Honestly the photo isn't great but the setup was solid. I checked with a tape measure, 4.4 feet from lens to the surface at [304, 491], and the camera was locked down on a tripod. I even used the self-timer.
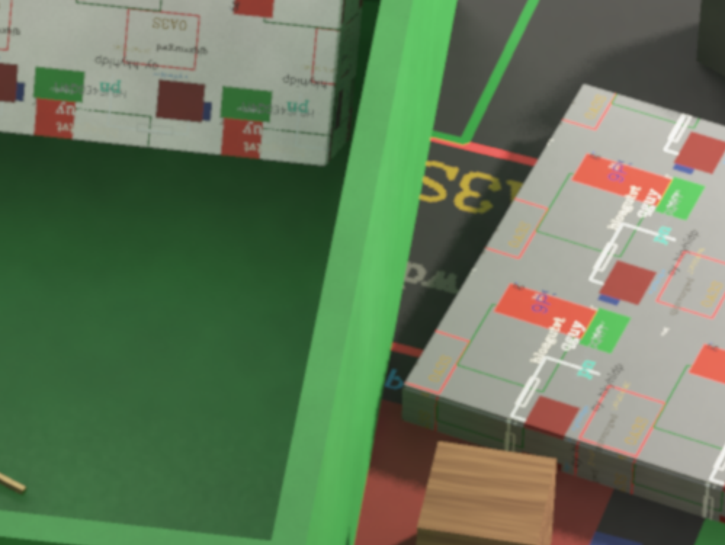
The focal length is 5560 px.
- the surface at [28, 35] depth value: 5 feet
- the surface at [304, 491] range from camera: 4.4 feet
